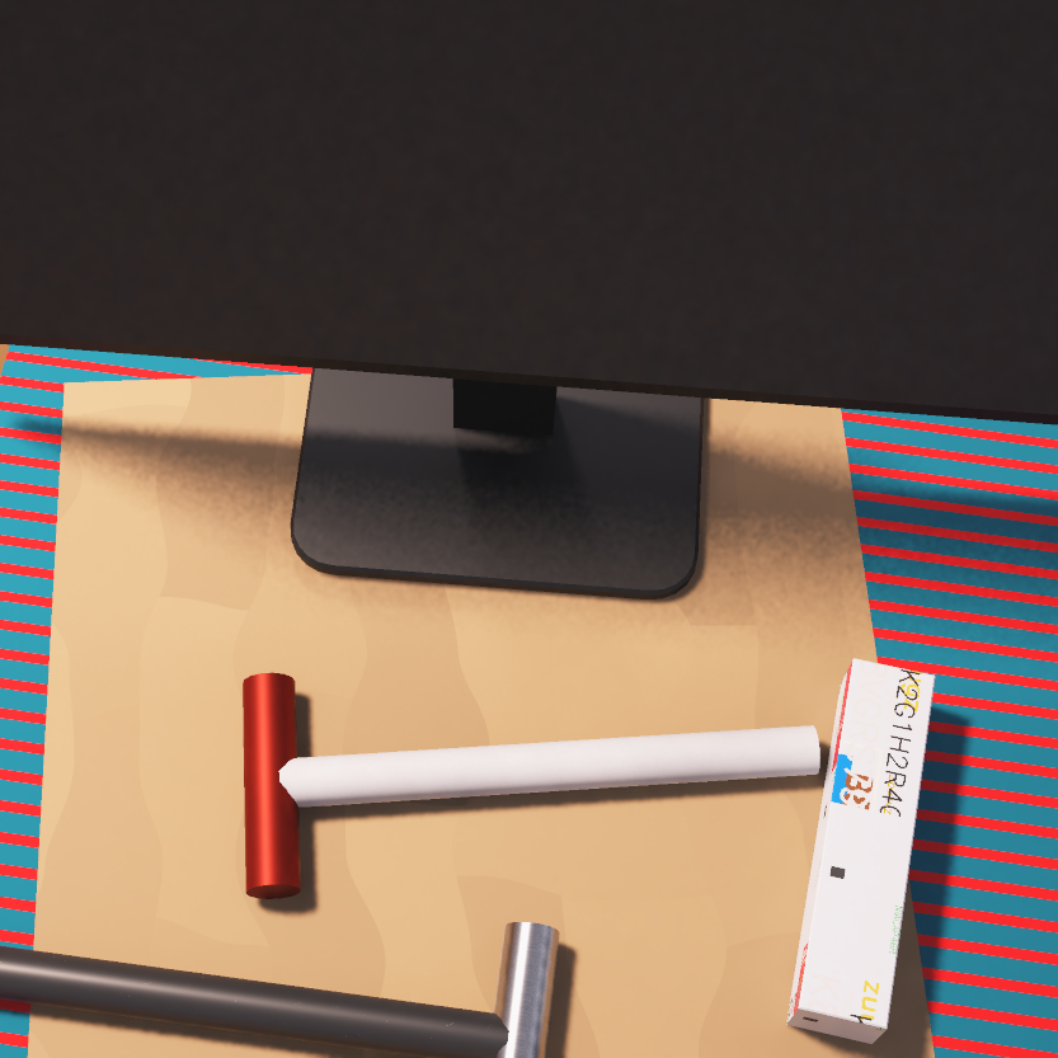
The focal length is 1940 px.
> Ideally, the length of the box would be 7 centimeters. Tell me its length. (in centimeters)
18.4 centimeters.
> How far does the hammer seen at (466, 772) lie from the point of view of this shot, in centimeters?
96.8 centimeters.
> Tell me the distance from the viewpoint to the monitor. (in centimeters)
85.9 centimeters.
